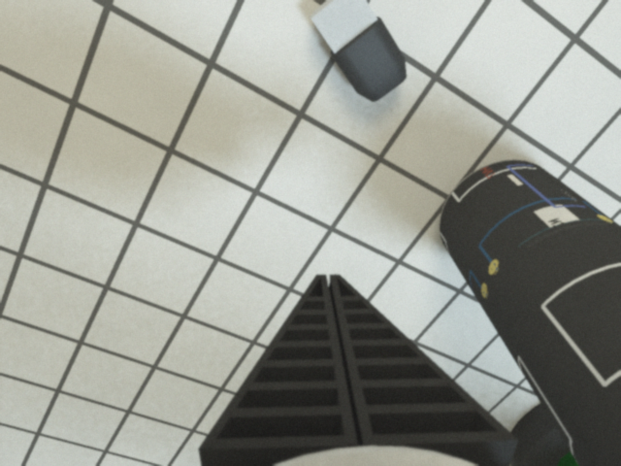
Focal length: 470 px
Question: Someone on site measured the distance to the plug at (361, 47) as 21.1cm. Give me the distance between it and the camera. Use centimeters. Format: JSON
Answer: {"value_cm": 21.1}

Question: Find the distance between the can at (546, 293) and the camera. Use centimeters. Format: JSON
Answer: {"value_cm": 18}

